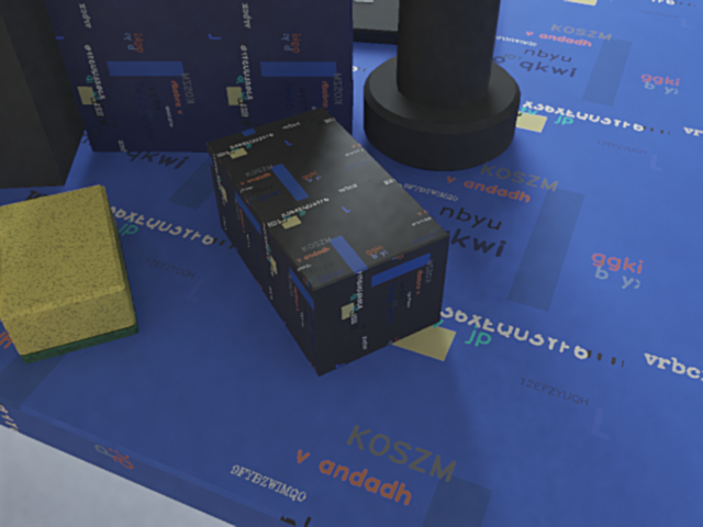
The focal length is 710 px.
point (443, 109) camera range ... 44cm
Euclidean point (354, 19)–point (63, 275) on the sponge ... 34cm
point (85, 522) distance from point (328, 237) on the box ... 78cm
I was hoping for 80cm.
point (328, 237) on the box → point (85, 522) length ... 78cm
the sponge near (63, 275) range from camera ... 34cm
